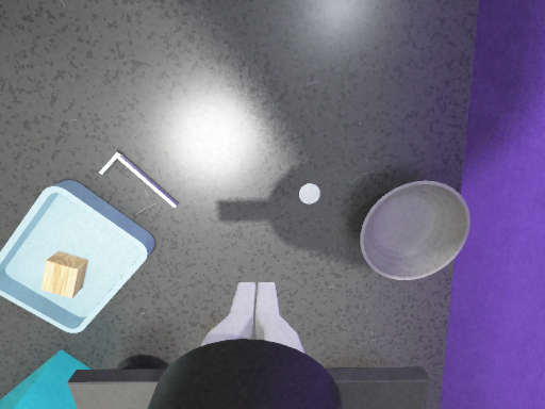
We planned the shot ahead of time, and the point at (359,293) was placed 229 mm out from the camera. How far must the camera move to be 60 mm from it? 169 mm
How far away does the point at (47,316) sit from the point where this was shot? about 209 mm
